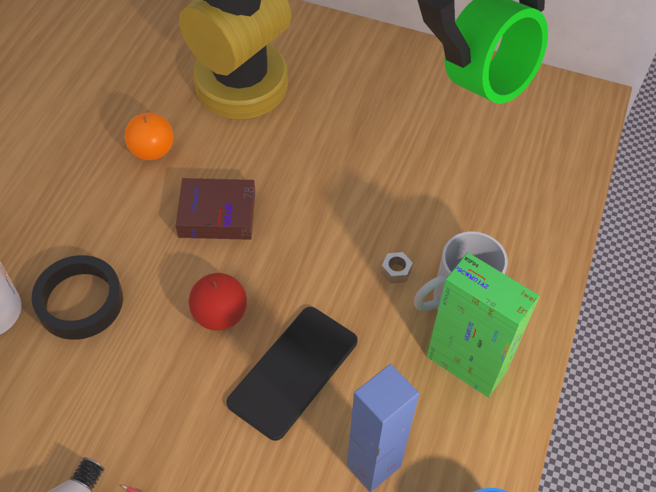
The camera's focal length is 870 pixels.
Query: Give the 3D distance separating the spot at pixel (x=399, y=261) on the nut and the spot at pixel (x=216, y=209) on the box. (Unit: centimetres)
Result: 23
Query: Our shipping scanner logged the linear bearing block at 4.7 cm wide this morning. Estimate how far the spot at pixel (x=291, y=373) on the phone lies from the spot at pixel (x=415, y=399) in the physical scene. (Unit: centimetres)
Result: 23.1
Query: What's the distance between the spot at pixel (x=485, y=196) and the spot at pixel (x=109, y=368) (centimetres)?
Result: 50.6
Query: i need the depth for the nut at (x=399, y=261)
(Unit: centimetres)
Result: 104.4
